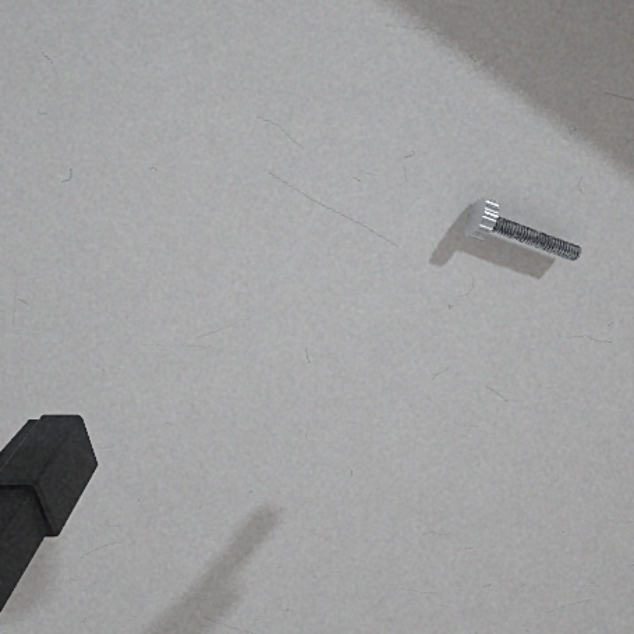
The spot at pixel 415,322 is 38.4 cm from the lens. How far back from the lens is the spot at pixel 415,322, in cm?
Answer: 38.4 cm
